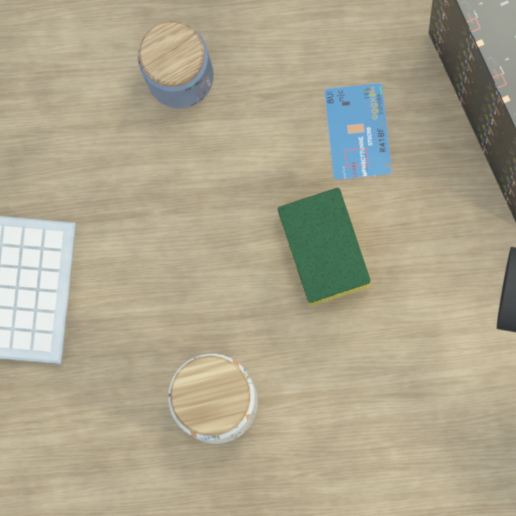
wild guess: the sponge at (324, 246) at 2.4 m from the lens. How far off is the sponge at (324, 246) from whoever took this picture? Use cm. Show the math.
True size: about 6.0 cm
Opposite edges: (292, 257), (355, 236)
Size in pixels = sqrt((355 - 292)^2 + (257 - 236)^2) = 66 px
Focal length: about 2520 px
Depth = focal length * true size / size in pixels = 2520 * 6.0 / 66 = 229.1 cm
